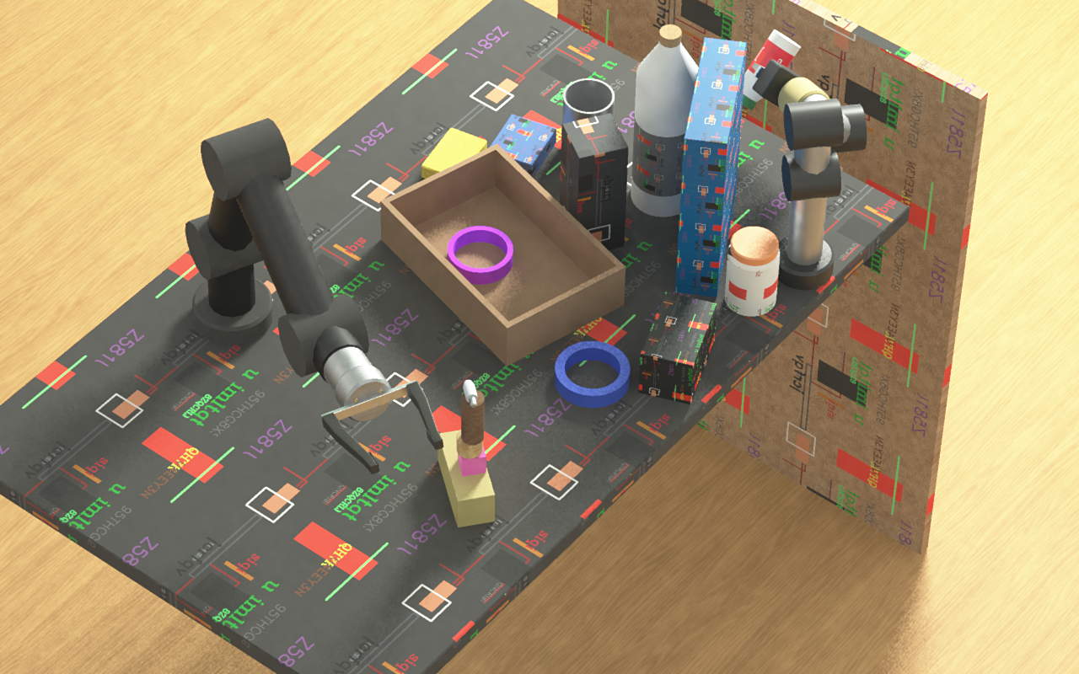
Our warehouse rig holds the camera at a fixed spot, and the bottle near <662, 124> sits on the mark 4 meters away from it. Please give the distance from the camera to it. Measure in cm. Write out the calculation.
Depth ≈ 400.0 cm (as stated)
No estimate is needed, so the answer is 400.0 cm.
